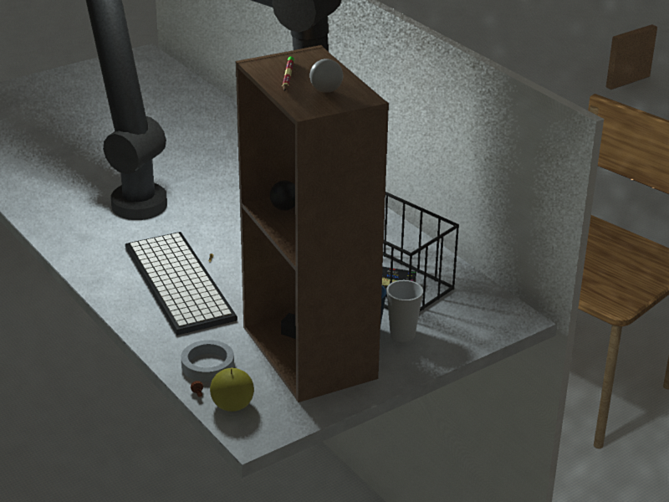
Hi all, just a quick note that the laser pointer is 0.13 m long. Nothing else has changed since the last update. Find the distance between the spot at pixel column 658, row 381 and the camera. approximately 4.05 m
